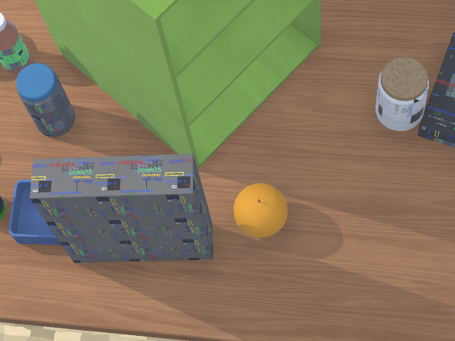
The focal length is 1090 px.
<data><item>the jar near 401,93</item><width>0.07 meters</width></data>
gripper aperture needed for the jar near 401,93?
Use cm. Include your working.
Real size ≈ 7.0 cm (from the question)
So the width is 7.0 cm.
